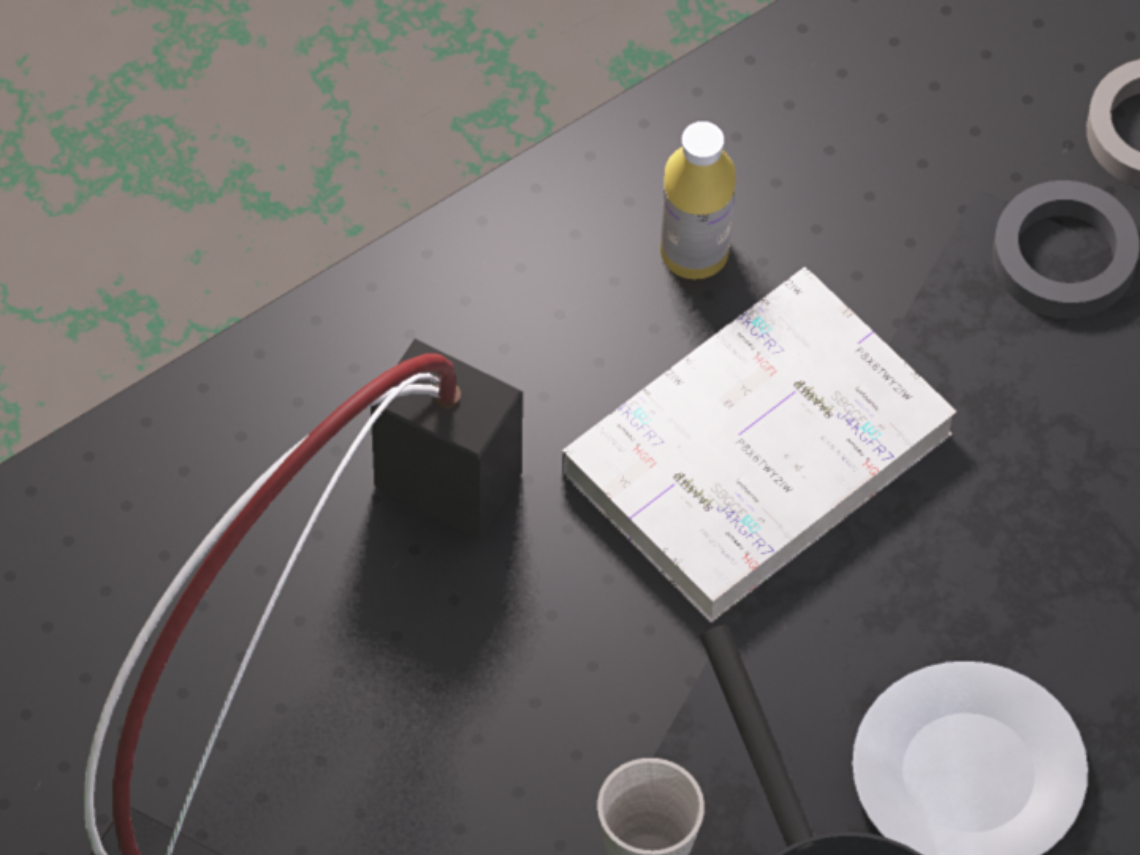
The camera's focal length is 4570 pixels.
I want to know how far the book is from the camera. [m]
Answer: 3.42 m
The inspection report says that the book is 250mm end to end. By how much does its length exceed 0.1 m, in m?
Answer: 0.15 m
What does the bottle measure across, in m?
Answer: 0.05 m
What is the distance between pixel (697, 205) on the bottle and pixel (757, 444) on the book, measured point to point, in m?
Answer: 0.19 m
